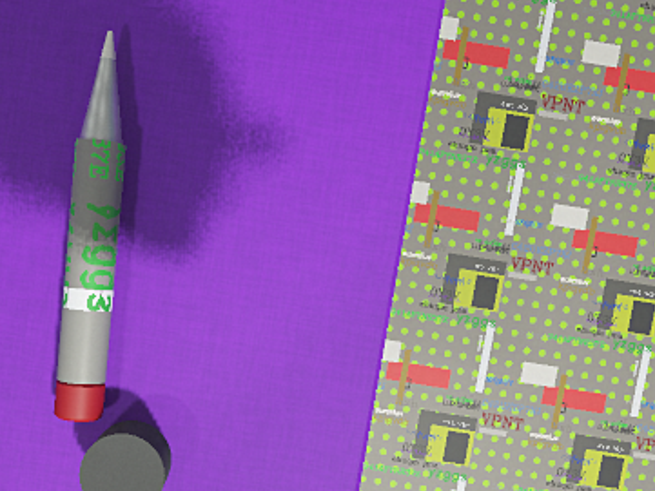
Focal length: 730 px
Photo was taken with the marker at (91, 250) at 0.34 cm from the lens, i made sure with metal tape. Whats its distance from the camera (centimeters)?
That 0.34 cm doesn't fit this picture. I'd estimate 23.7 cm.
